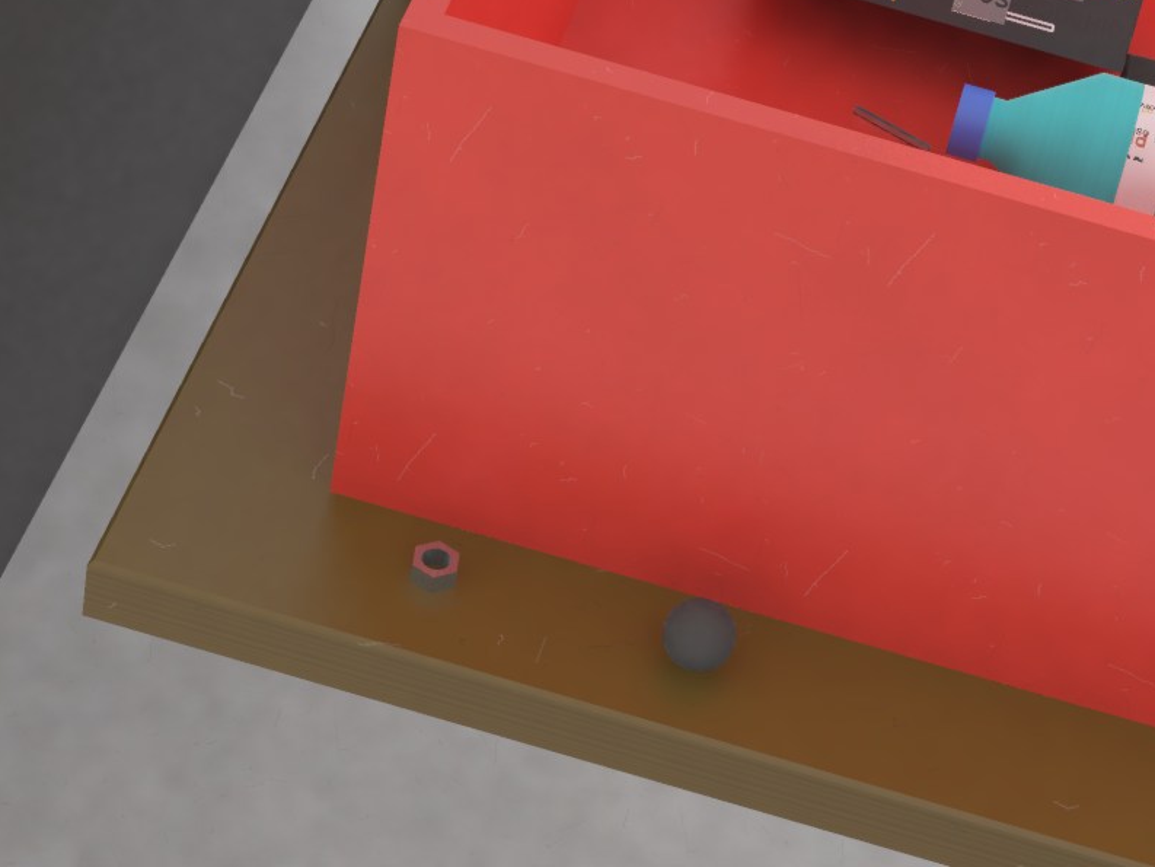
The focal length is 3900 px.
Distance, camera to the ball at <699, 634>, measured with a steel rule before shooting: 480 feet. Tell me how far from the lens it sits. Roughly 4.5 feet. The 480 feet figure must have the wrong number or unit.
